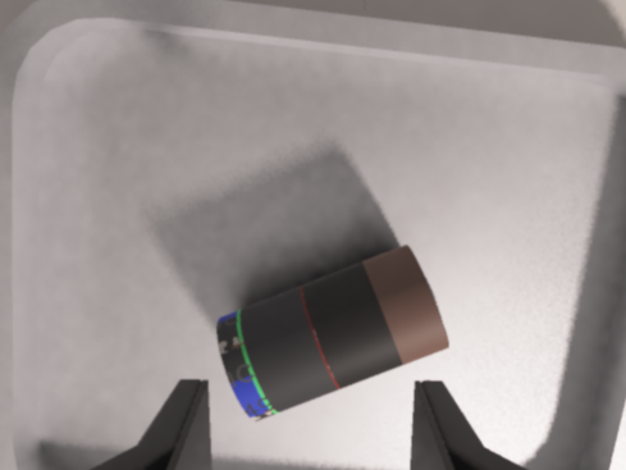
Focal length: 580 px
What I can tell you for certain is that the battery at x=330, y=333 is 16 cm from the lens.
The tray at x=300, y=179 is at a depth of 18 cm.
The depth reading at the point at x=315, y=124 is 18 cm.
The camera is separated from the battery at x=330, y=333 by 16 cm.
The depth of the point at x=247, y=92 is 18 cm.
